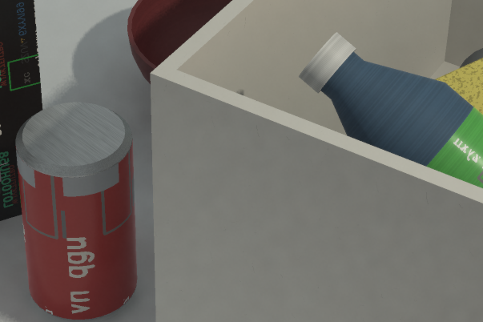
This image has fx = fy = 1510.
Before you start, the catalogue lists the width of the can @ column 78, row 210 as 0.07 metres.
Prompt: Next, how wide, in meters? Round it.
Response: 0.07 metres

